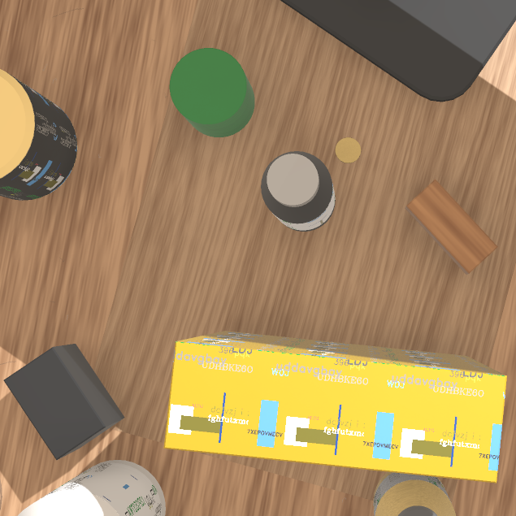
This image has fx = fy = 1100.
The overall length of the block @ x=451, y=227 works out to 6.2 cm.
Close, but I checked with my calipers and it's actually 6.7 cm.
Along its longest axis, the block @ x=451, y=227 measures 6.7 cm.
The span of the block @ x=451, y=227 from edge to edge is 3.1 cm.
